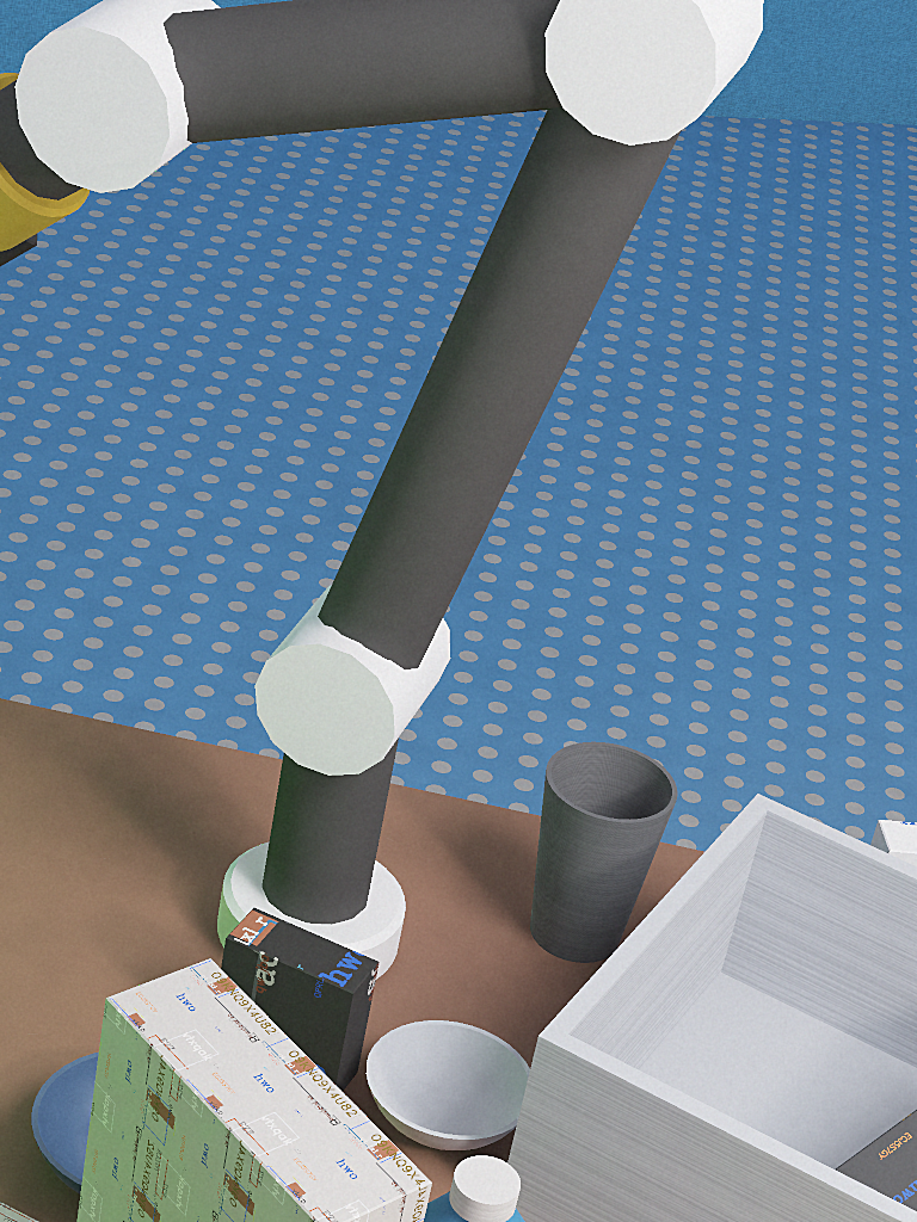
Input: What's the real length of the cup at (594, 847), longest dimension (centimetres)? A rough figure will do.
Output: 12 cm
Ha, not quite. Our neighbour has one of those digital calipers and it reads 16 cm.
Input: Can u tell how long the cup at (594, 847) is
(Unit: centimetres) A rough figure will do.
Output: 16 cm
